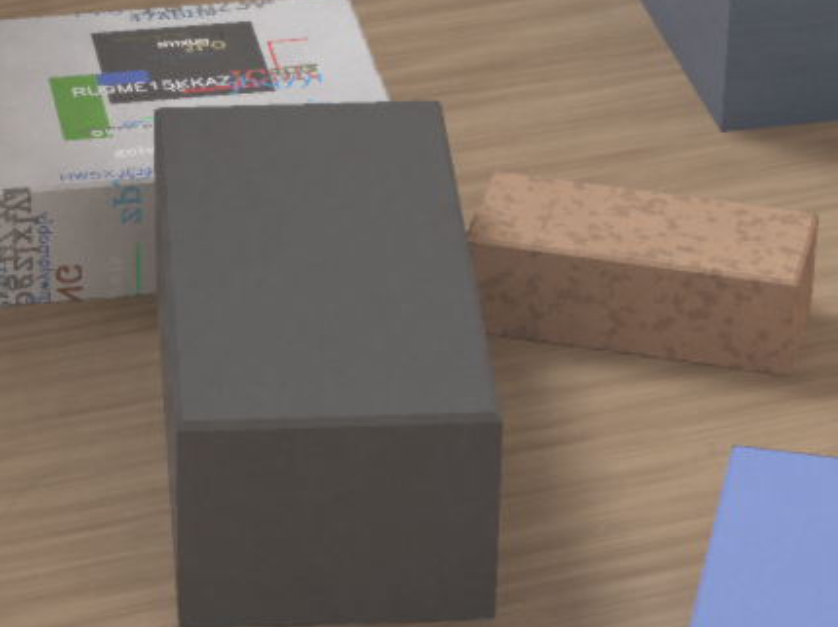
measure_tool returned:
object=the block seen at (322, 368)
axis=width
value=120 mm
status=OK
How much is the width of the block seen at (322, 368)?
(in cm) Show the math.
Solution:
Physical size = 12.0 cm (given)
So the width is 12.0 cm.
